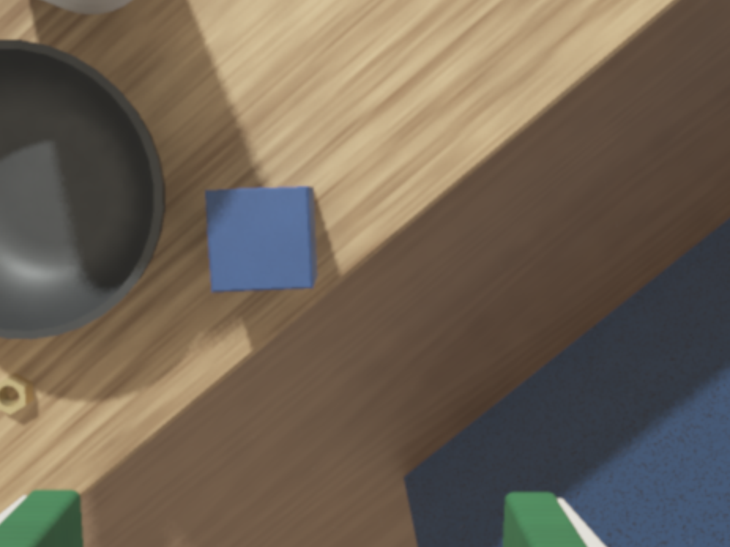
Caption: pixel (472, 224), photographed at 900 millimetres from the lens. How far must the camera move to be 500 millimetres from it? That comes to 400 millimetres.
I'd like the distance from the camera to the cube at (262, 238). The camera is 209 millimetres from the cube at (262, 238).
